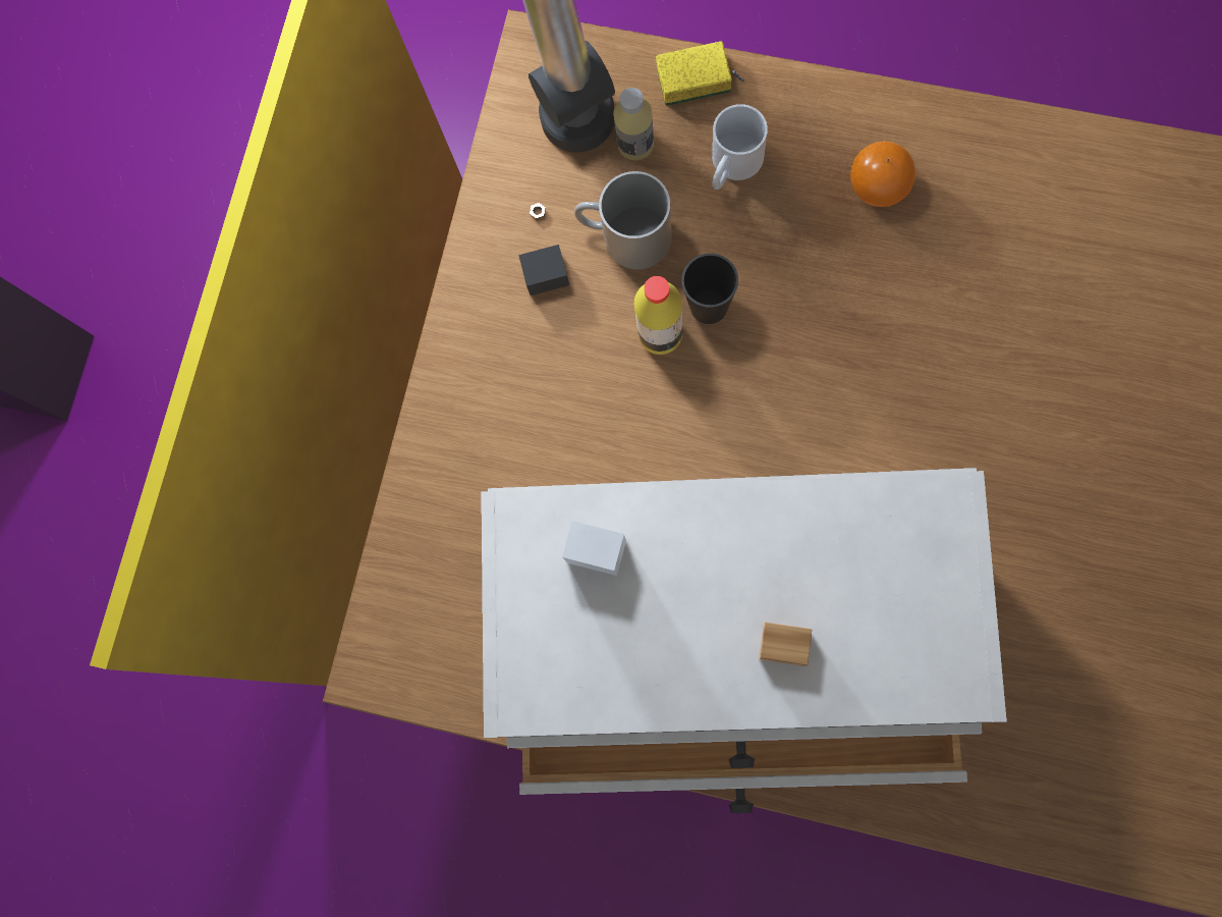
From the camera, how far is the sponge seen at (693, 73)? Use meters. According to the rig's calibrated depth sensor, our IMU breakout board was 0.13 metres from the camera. The camera is 1.7 metres from the sponge seen at (693, 73).
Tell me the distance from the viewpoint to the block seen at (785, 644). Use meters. About 1.26 metres.
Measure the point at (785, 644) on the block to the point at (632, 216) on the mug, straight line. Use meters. Roughly 0.69 metres.
